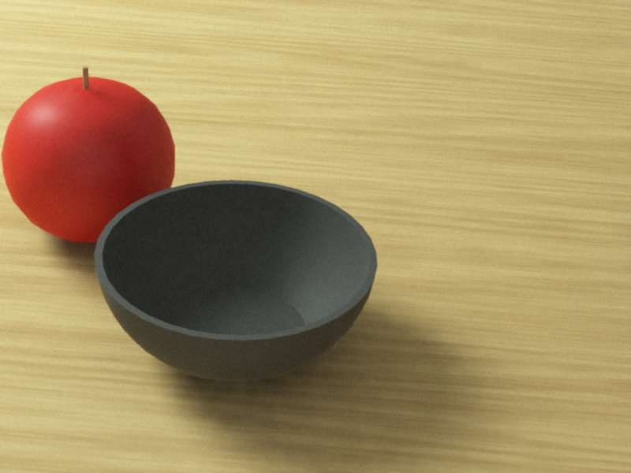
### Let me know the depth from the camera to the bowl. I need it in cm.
52.3 cm

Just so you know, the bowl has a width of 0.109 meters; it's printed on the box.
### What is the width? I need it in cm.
10.9 cm

